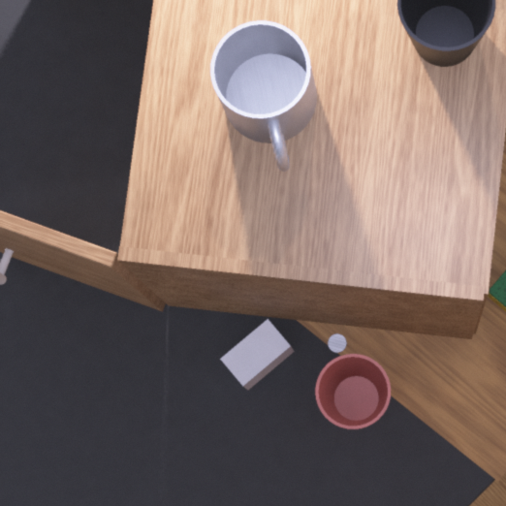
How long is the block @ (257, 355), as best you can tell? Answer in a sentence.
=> The true length of the block @ (257, 355), not its pixel size, is 6 cm.
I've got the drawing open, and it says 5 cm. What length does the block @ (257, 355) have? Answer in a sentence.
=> The overall length of the block @ (257, 355) works out to 5 cm.
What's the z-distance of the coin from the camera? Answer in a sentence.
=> Along the camera's viewing axis, the coin is 146 cm out.
